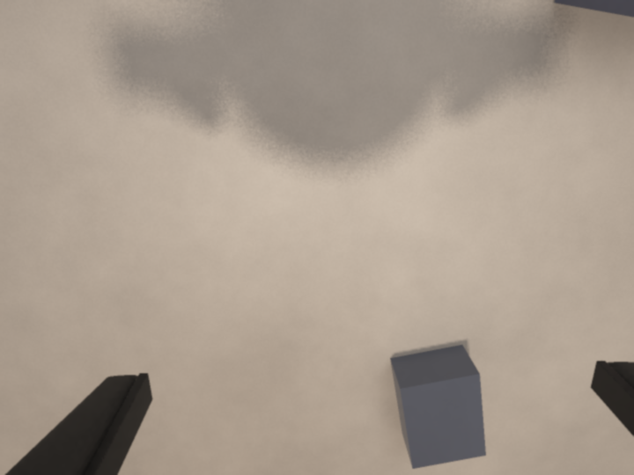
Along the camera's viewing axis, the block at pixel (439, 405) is 21.2 centimetres out.
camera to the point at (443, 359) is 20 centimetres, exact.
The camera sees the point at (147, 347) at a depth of 19.9 centimetres.
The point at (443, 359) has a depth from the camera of 20 centimetres.
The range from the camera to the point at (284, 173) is 17.5 centimetres.
